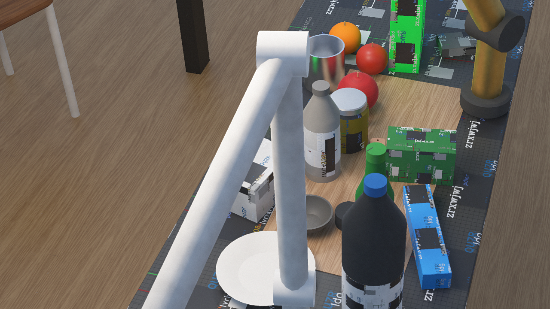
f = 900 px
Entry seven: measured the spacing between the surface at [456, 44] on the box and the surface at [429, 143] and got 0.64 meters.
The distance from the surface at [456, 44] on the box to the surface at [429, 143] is 0.64 meters.
